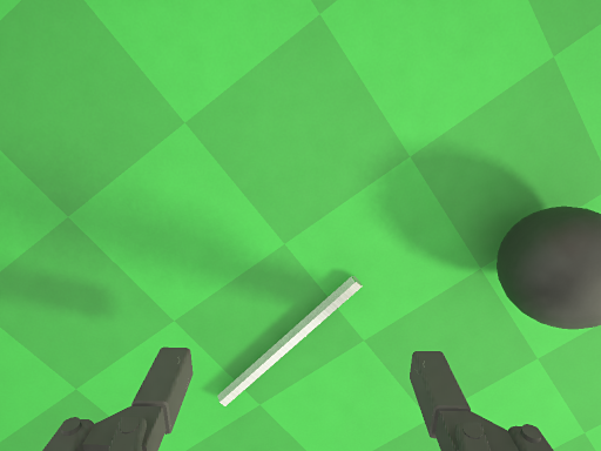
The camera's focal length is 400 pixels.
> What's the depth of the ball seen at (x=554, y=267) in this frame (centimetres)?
11.8 cm.
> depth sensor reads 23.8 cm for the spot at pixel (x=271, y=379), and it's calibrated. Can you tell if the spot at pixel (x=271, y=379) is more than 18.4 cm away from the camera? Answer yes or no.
Yes.
